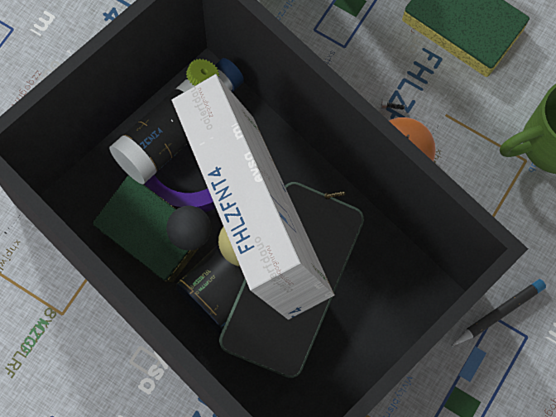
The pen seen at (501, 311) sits 98.4 cm from the camera.
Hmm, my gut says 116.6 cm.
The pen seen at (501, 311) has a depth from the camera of 98.4 cm.
